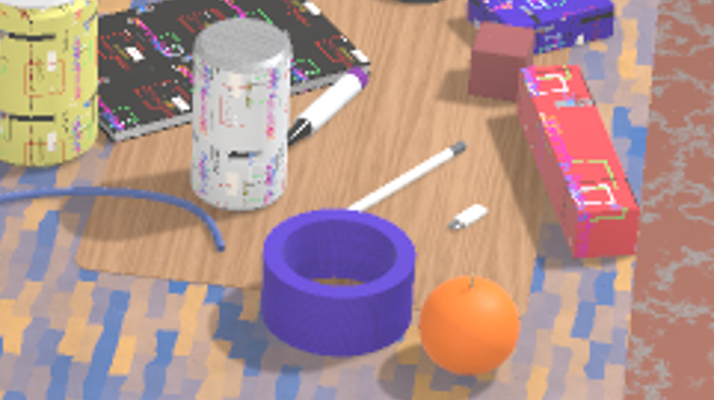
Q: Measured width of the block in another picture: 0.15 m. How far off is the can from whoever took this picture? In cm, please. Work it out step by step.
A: Real span ≈ 6.5 cm
Edges: (194, 115), (288, 115)
Apparent span = 288 − 194 = 94 px
Focal length ≈ 3670 px
Depth = focal length × real span / apparent span = 3670 × 6.5 / 94 = 253.8 cm
